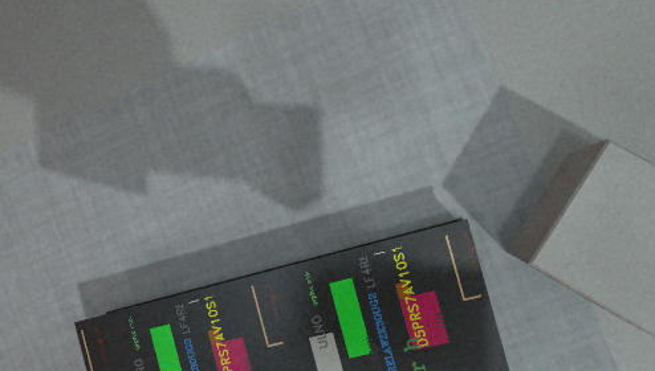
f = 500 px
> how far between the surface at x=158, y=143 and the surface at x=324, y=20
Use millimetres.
108 millimeters
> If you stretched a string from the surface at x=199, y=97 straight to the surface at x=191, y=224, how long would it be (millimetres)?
Roughly 67 millimeters in a straight line.
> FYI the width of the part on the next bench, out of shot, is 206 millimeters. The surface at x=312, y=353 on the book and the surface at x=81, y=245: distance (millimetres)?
Estimated: 145 millimeters.
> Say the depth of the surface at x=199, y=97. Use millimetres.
I'd estimate 266 millimeters.
